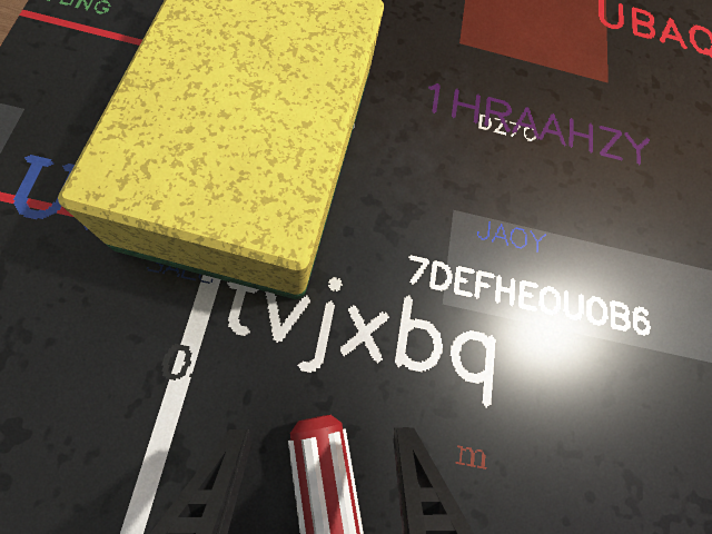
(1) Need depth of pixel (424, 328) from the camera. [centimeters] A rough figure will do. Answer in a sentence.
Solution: I'd say 16 cm.
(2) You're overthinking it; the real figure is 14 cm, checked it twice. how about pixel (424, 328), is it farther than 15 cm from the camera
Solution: no
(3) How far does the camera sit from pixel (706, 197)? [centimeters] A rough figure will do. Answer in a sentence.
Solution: It's 17 cm away.
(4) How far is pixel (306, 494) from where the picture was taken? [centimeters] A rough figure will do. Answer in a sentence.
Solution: The depth is 11 cm.
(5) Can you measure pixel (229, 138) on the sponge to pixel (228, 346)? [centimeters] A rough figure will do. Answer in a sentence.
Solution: I get 6 cm.
